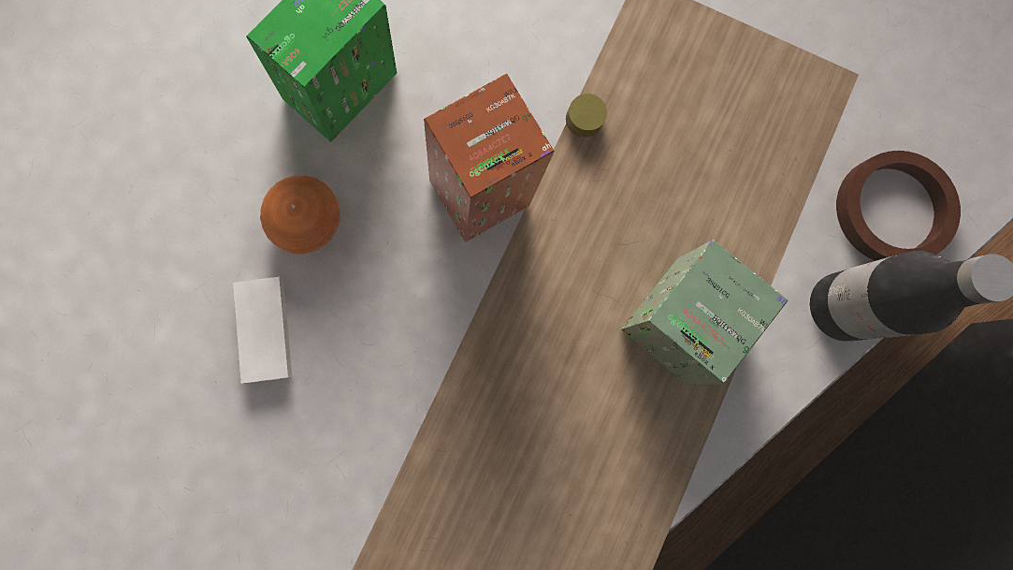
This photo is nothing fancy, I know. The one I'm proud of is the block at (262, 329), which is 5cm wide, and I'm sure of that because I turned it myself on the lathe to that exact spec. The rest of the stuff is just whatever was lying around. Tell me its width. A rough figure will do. The block at (262, 329) has a width of 5cm.
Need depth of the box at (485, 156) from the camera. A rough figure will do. The distance from the camera to the box at (485, 156) is 75cm.
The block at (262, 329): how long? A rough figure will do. The overall length of the block at (262, 329) works out to 10cm.
